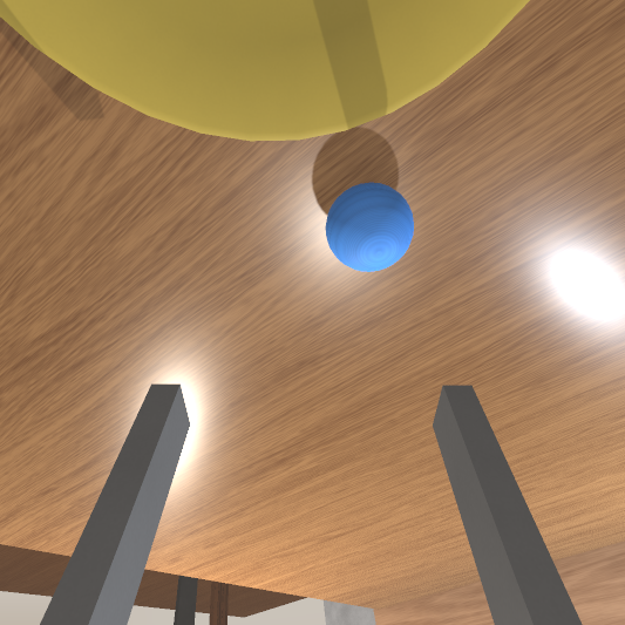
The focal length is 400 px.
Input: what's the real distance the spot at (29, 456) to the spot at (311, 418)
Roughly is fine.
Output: Approximately 9 inches
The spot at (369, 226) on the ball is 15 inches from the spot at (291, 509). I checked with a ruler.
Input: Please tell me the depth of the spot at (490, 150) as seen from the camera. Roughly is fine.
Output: Approximately 7 inches
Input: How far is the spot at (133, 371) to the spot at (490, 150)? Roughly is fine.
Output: Approximately 9 inches
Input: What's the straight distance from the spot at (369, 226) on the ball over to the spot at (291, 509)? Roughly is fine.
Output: 15 inches
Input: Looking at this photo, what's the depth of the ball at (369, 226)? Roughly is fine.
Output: Approximately 6 inches
